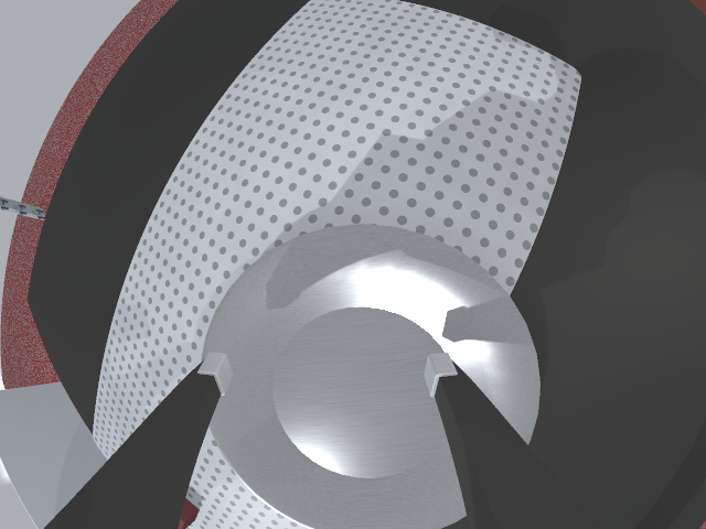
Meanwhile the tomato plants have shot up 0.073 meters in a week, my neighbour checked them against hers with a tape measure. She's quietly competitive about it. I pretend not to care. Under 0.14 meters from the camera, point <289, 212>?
No.

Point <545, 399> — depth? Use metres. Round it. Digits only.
0.14

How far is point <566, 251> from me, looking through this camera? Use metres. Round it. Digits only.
0.14

